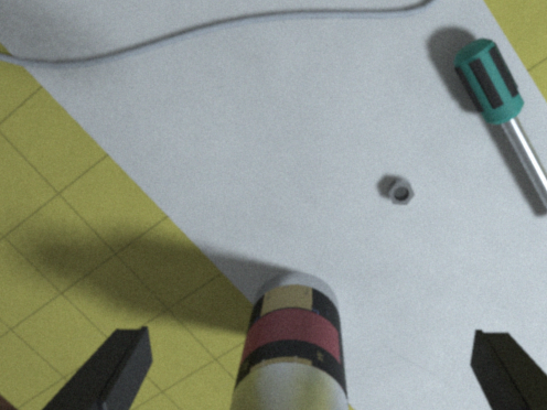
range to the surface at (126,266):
11 inches.
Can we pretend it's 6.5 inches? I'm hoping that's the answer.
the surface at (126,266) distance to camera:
11 inches.
